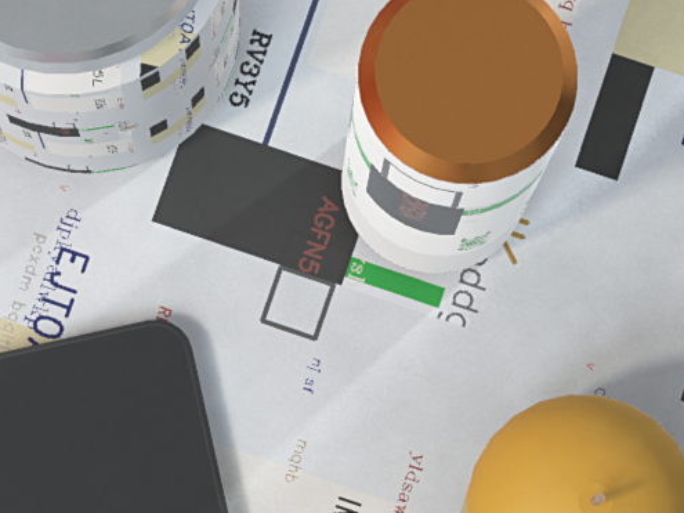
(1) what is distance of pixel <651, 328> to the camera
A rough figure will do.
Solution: approximately 75 centimeters
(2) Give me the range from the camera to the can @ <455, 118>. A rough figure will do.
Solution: approximately 63 centimeters
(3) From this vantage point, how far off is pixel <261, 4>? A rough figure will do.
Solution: approximately 77 centimeters
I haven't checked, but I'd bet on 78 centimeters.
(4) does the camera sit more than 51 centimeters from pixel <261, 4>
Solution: yep
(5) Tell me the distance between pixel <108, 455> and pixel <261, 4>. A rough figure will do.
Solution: approximately 14 centimeters
